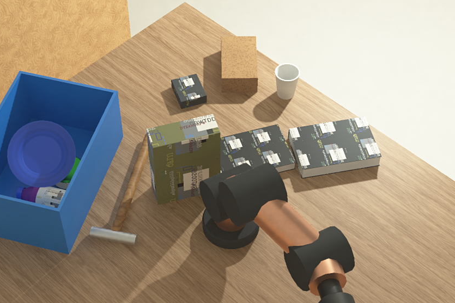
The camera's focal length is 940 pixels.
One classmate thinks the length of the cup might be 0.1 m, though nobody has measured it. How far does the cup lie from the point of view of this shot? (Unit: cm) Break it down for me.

True span ≈ 9.4 cm
Edges: (287, 63), (287, 99)
Span in pixels = 99 − 63 = 36 px
Depth = focal length × true span / span in pixels = 940 × 9.4 / 36 = 245.4 cm
